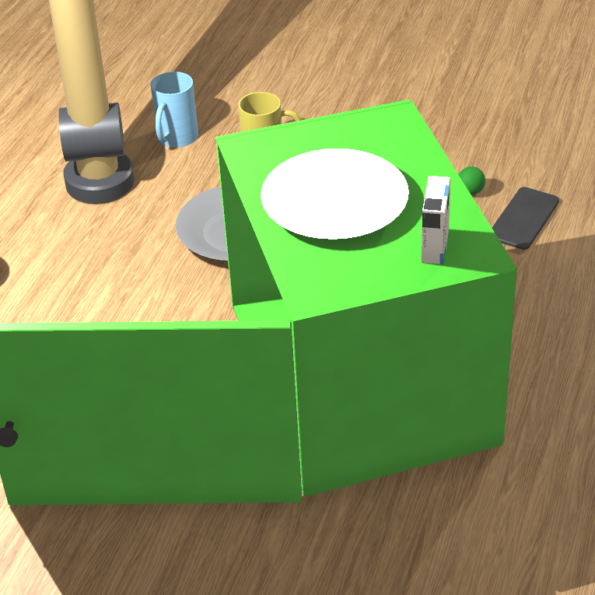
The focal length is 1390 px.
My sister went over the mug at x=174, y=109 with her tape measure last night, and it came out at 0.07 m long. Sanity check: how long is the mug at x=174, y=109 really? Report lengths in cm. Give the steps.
Real span: about 7.0 cm (your figure)
Answer: 7.0 cm
